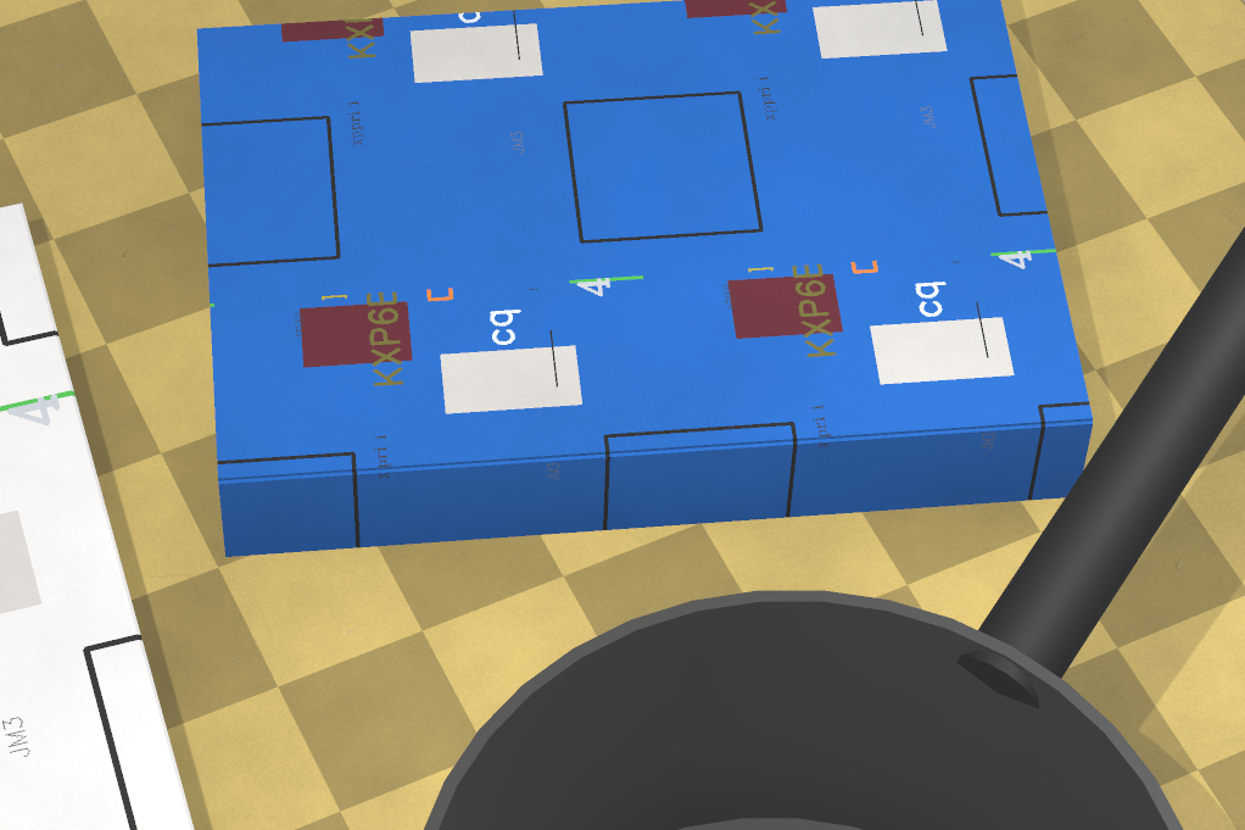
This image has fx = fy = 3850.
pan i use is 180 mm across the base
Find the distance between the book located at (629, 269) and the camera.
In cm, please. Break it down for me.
Real size ≈ 22.0 cm
Edge pixels: (210, 292), (1052, 240)
Apparent size = sqrt((1052 - 210)^2 + (292 - 240)^2) = 844 px
Distance from the camera = focal length * real size / apparent size = 3850 * 22.0 / 844 = 100.4 cm
